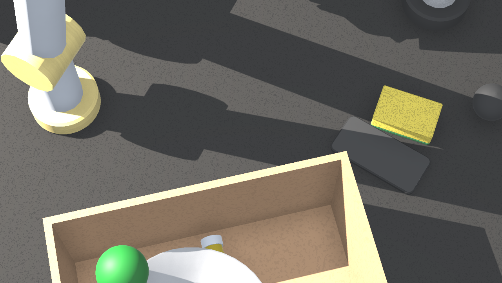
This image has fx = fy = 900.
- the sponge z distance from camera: 135 cm.
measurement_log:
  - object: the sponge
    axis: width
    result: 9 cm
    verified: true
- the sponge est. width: 9 cm.
